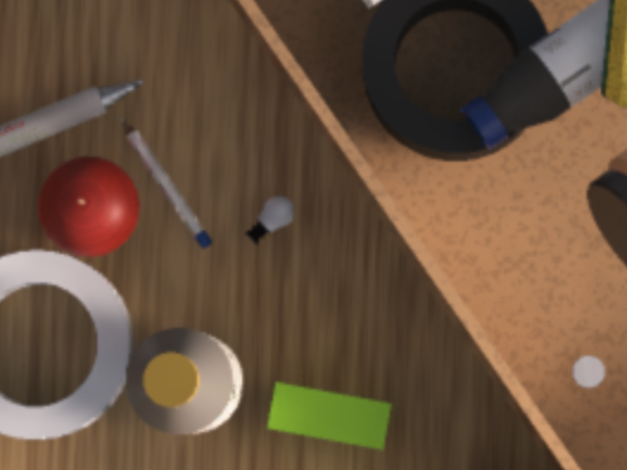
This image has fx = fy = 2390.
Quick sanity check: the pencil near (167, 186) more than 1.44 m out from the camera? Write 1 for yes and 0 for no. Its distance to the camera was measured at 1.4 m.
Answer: 0
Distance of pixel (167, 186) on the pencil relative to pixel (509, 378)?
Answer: Measured point to point, pixel (167, 186) on the pencil and pixel (509, 378) are 0.25 m apart.
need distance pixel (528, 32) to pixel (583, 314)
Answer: Measured point to point, pixel (528, 32) and pixel (583, 314) are 0.17 m apart.
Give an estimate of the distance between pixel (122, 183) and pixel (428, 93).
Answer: From pixel (122, 183) to pixel (428, 93) it is 0.19 m.
